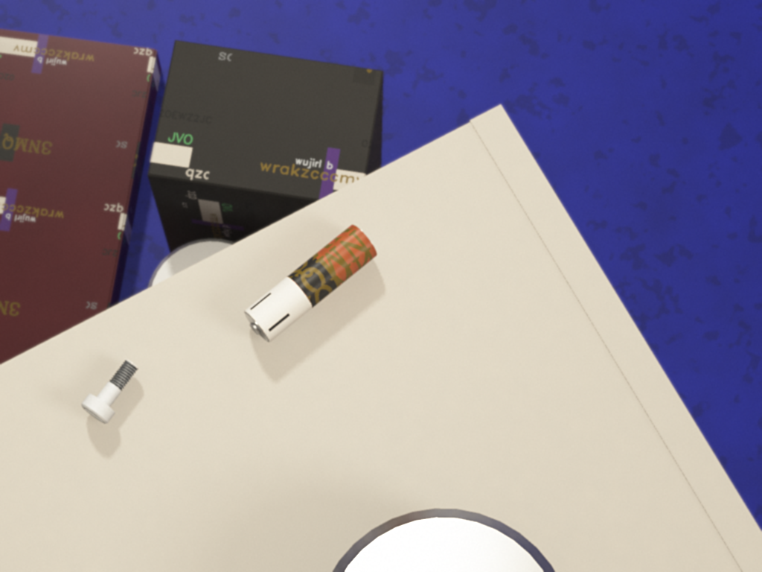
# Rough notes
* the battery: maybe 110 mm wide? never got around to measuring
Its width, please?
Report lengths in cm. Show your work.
Distance from the camera ≈ 72.0 cm
Edge pixels: (297, 268), (322, 299)
Size in pixels = √((322 - 297)² + (299 - 268)²) = 40 px
Focal length ≈ 2050 px
Physical size = distance from the camera × size in pixels / focal length = 72.0 × 40 / 2050 = 1.4 cm
